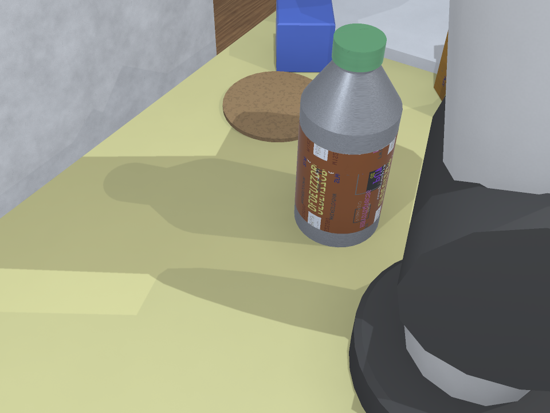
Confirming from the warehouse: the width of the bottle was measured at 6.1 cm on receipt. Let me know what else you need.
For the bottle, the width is 6.1 cm.
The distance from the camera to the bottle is 35.9 cm.
